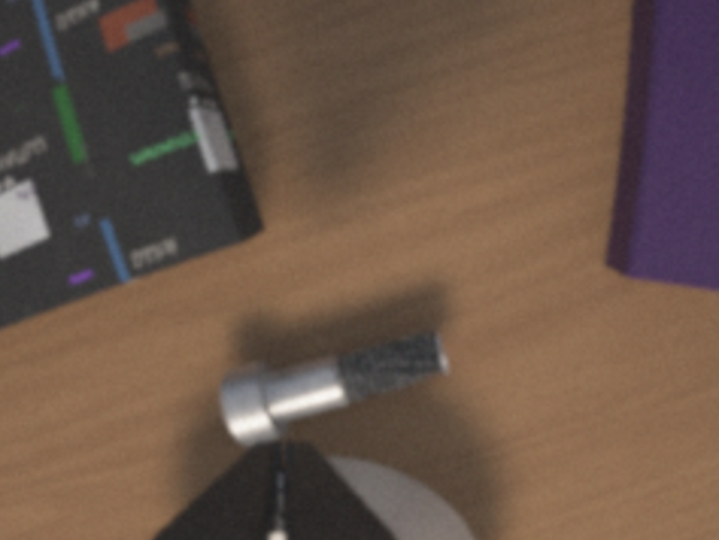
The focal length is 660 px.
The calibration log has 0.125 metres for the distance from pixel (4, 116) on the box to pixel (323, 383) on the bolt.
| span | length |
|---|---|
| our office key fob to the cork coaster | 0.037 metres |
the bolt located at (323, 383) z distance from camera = 0.19 metres
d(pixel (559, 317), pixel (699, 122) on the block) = 0.075 metres
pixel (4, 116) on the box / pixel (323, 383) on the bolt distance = 0.125 metres
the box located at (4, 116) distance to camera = 0.171 metres
